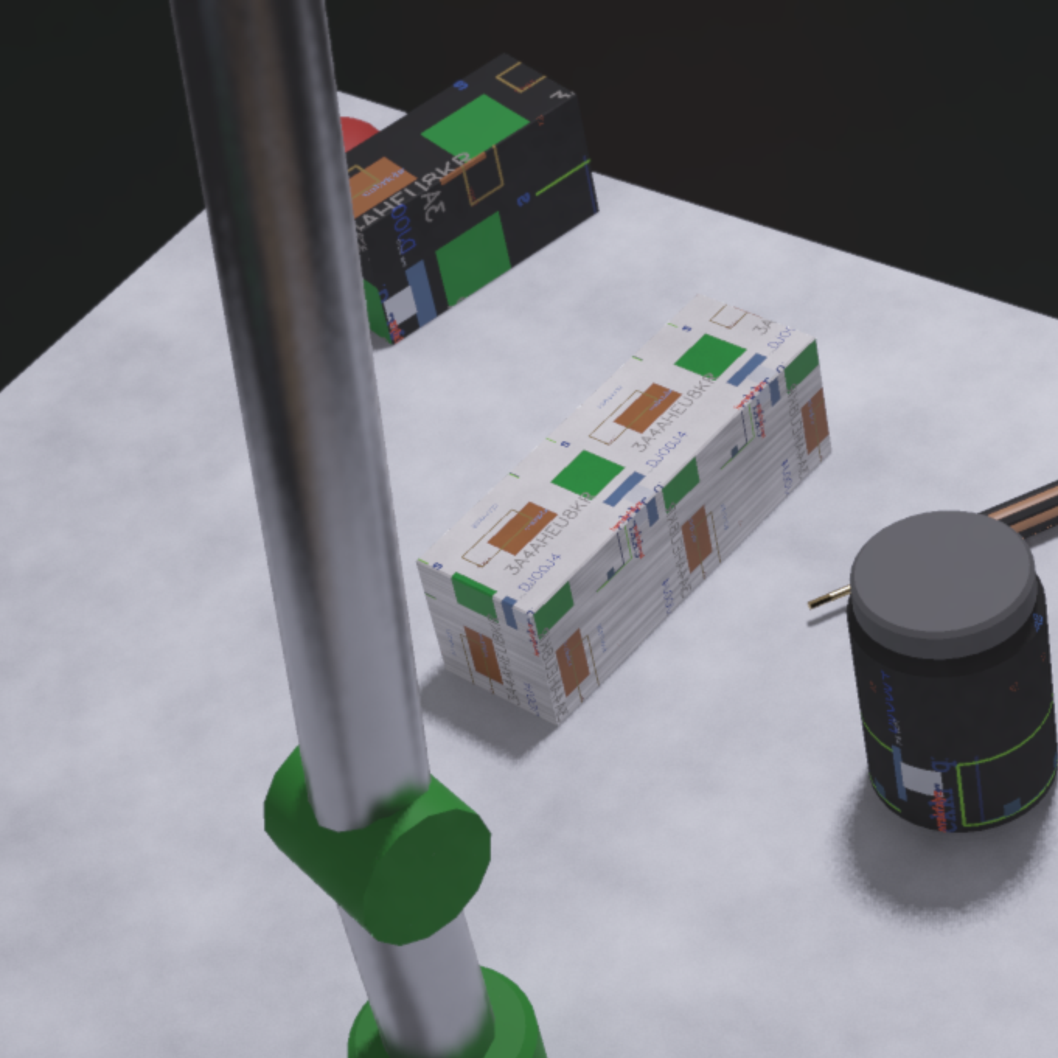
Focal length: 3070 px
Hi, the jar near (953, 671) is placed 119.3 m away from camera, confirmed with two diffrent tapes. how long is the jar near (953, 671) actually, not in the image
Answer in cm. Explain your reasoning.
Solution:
119.3 m can't be right, so I'll go by the picture.
Depth ≈ 119.3 cm
Opposite edges: (938, 512), (965, 832)
Apparent size = sqrt((965 - 938)^2 + (832 - 512)^2) = 321 px
True size = depth * apparent size / focal length = 119.3 * 321 / 3070 = 12.5 cm
